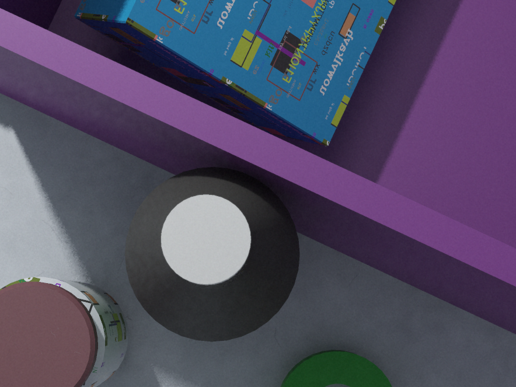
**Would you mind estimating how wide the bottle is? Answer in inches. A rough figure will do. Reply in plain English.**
The width of the bottle is 3 in.

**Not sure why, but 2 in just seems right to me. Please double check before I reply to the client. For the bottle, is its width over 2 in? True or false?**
True.

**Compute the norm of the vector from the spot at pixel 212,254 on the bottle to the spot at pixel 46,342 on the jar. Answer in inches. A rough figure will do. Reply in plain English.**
Straight-line distance, the spot at pixel 212,254 on the bottle to the spot at pixel 46,342 on the jar: 7 in.

